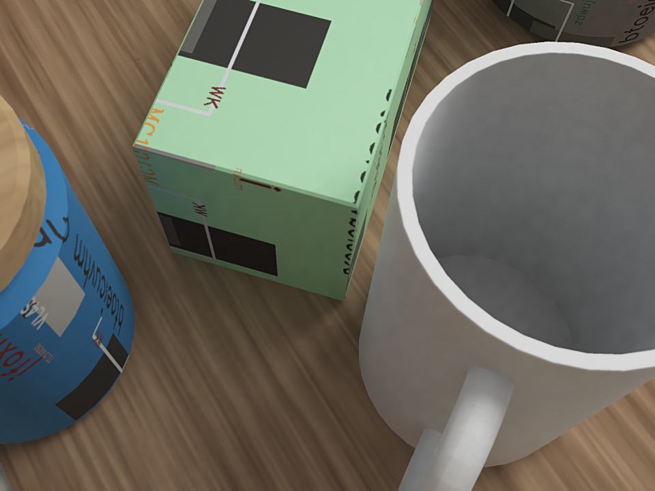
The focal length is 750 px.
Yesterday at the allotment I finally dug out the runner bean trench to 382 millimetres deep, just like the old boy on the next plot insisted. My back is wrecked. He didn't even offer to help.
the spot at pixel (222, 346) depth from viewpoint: 256 millimetres
